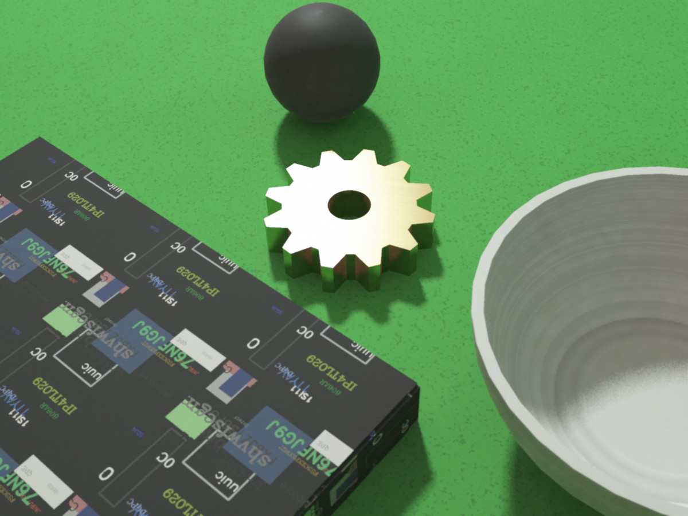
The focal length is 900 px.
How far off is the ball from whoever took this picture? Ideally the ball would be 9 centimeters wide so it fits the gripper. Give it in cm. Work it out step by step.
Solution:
Real size ≈ 4.2 cm
Endpoints: (280, 103), (363, 20)
Size in pixels = √((363 − 280)² + (103 − 20)²) = 117 px
Depth = focal length × real size / size in pixels = 900 × 4.2 / 117 = 32.3 cm
